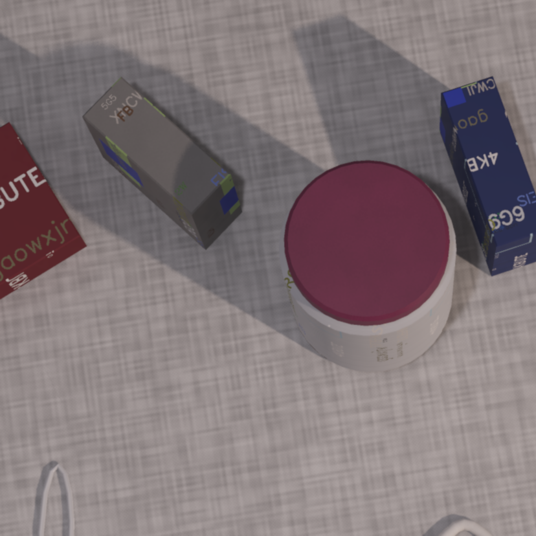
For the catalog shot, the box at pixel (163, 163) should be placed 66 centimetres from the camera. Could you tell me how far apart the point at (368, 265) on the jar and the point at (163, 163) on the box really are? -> 13.5 centimetres
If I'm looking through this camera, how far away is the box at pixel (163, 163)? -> 111.5 centimetres
